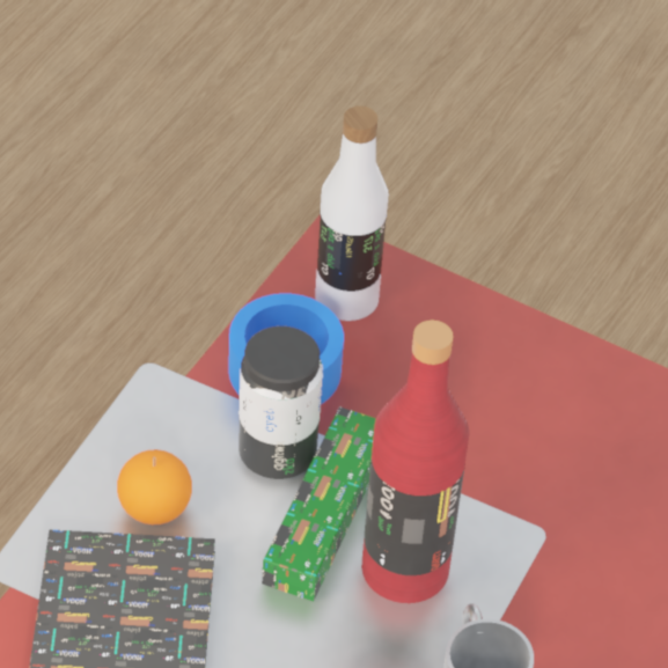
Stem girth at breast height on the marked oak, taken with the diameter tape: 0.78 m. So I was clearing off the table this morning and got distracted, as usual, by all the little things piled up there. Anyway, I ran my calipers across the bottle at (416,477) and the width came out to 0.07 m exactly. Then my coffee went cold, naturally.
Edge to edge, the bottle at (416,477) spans 0.07 m.
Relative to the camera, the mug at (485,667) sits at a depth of 1.83 m.
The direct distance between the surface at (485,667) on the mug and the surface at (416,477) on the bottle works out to 0.17 m.
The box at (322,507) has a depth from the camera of 1.91 m.
